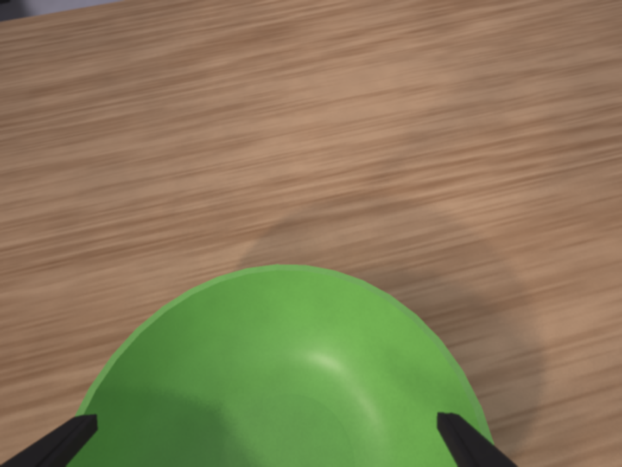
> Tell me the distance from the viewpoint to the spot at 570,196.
Approx. 24.9 centimeters.
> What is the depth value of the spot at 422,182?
Approx. 26.2 centimeters.
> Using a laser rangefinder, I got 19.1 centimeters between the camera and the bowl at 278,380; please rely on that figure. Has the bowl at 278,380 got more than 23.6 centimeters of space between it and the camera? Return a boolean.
False
